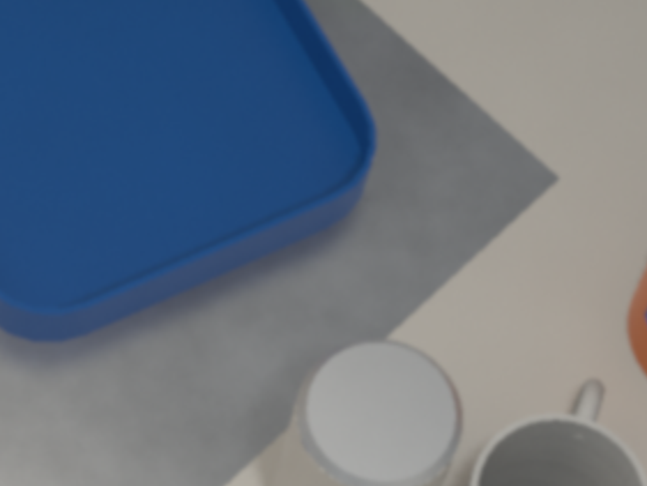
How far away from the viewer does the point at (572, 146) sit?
158 cm

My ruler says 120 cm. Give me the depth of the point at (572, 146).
120 cm

